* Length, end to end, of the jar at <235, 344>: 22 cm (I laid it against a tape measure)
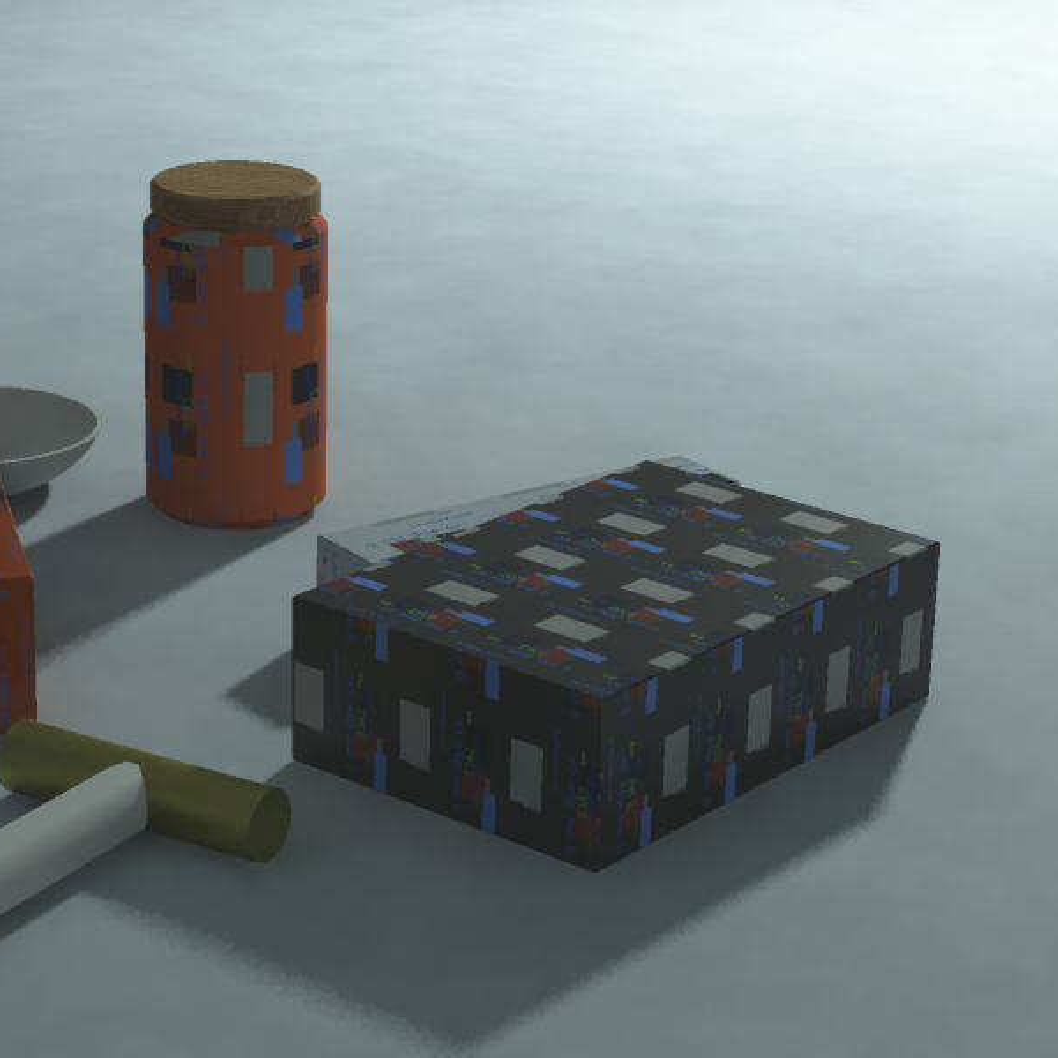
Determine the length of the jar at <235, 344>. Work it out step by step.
True size = 22.0 cm (from the question)
So the length is 22.0 cm.
